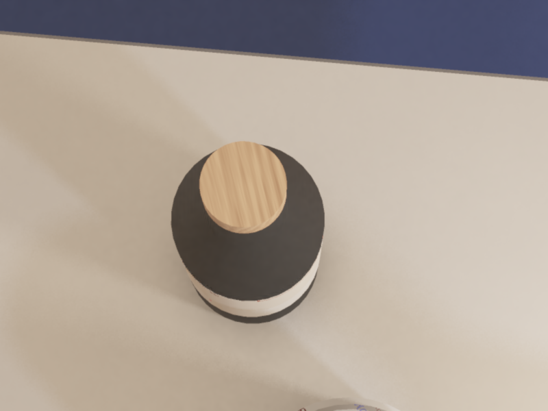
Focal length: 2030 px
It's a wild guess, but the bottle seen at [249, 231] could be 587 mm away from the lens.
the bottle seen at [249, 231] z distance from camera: 707 mm
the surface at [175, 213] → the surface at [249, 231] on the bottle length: 82 mm
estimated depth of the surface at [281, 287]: 784 mm
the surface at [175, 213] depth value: 783 mm
